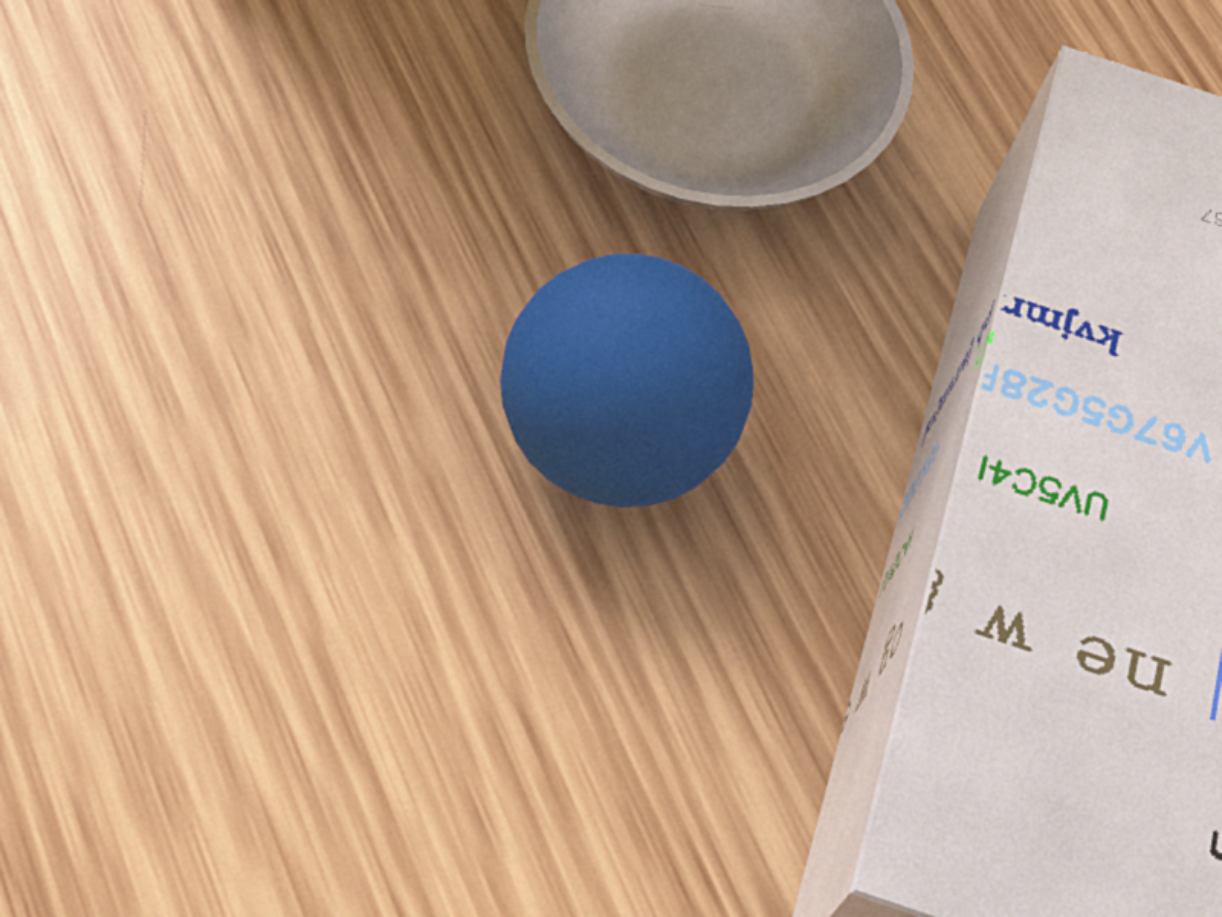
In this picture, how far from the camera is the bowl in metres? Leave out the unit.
0.524
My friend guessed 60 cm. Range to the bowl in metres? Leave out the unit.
0.524
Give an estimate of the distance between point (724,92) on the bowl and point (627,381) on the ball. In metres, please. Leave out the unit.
0.131
